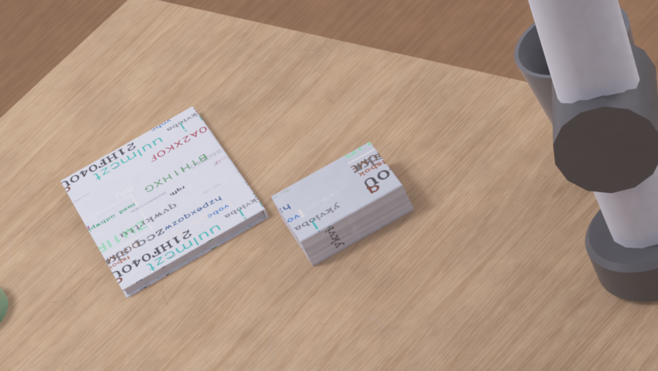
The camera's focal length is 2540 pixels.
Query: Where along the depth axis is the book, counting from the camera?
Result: 6.6 ft
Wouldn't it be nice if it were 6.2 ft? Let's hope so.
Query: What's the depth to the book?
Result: 6.6 ft
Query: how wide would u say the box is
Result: 0.3 ft
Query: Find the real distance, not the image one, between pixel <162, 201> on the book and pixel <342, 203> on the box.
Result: 0.6 ft
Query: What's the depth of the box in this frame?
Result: 6.2 ft
